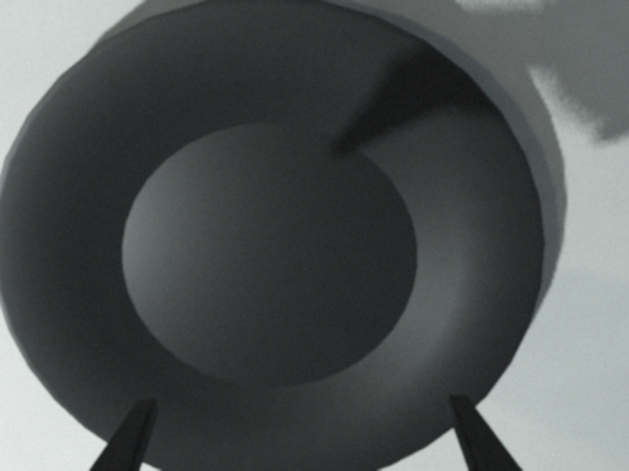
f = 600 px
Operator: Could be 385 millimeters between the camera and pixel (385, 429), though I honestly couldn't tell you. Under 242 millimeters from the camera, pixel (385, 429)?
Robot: no
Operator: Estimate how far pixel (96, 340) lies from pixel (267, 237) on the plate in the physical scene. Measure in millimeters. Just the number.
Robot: 97
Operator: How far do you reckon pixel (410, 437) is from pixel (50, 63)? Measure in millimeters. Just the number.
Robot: 240
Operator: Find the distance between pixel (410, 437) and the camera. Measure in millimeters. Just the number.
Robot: 305
